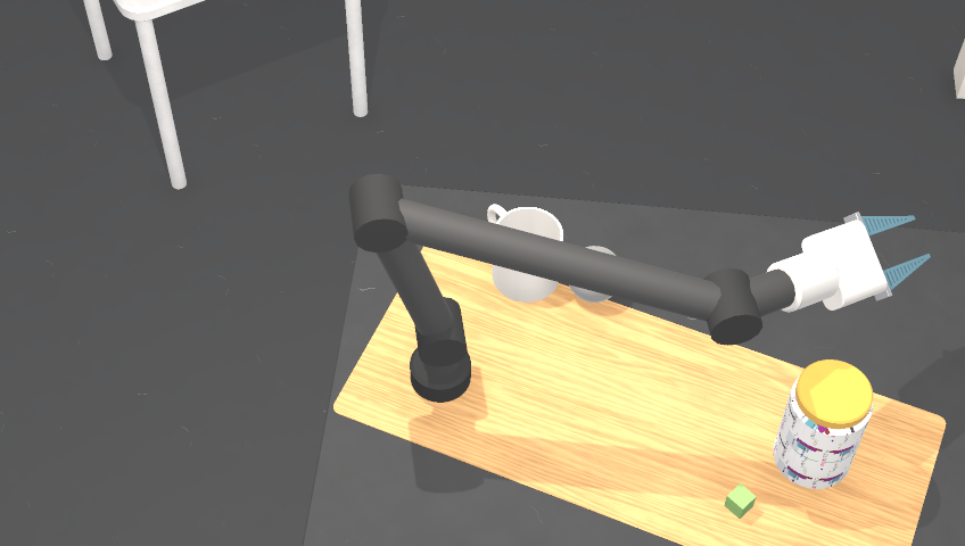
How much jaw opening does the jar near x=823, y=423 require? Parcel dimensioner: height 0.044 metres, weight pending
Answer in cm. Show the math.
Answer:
Distance ≈ 163.7 cm
Endpoints: (784, 411), (861, 437)
Apparent size = √((861 - 784)² + (437 - 411)²) = 81 px
Focal length ≈ 1560 px
Physical size = distance × apparent size / focal length = 163.7 × 81 / 1560 = 8.5 cm
